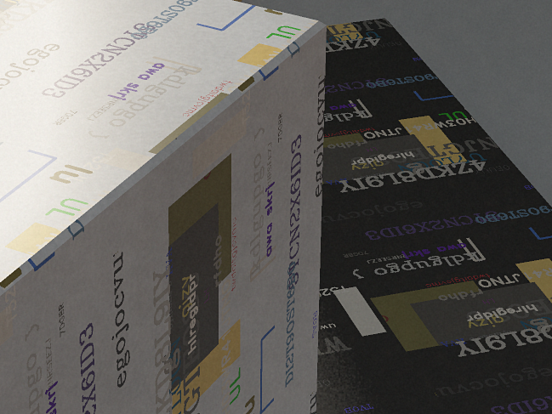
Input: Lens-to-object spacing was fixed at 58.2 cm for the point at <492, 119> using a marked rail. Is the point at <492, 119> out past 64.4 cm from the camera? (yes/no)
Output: no
